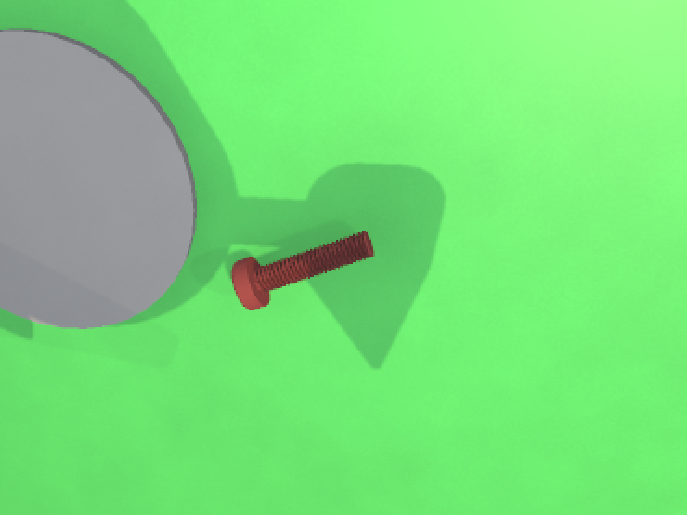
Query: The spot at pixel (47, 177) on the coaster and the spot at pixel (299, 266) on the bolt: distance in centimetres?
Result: 7.8 cm
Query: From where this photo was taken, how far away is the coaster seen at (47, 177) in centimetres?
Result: 18.2 cm
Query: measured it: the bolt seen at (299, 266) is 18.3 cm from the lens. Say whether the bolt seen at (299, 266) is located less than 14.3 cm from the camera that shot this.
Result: No
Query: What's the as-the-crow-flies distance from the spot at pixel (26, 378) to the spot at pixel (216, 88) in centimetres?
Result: 12.7 cm
